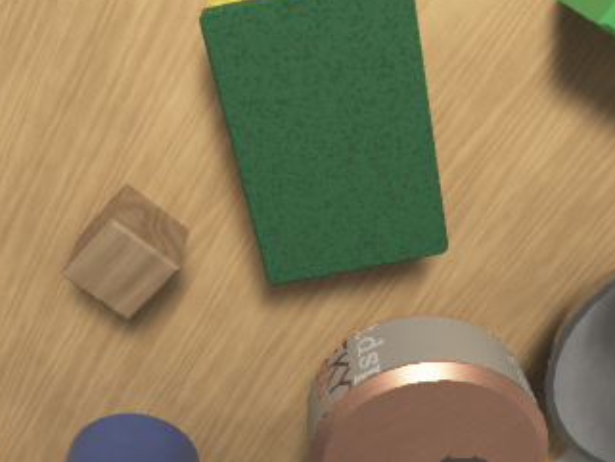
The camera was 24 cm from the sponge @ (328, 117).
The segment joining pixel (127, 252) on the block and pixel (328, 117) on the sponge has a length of 8.7 cm.
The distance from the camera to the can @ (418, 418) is 29.6 cm.
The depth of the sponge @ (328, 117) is 24 cm.
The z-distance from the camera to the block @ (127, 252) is 26.5 cm.
